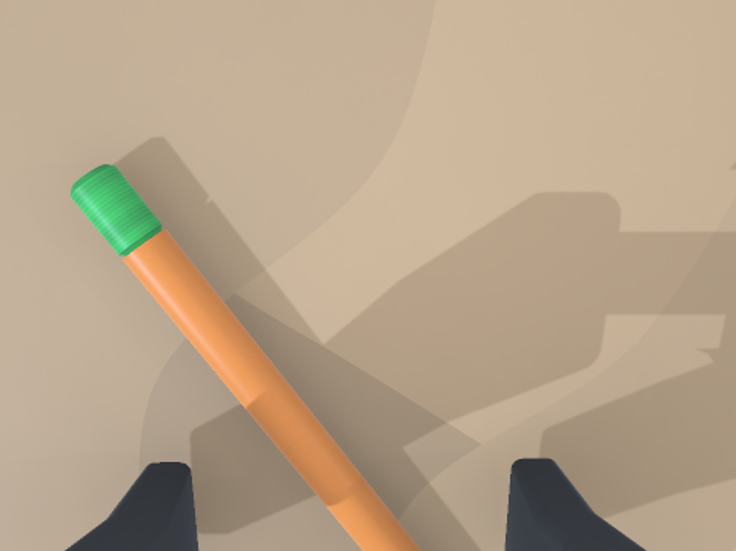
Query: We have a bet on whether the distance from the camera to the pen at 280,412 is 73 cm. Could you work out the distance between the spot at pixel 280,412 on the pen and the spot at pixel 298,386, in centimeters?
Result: Approximately 0.9 cm.
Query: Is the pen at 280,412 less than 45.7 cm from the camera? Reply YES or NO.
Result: YES.
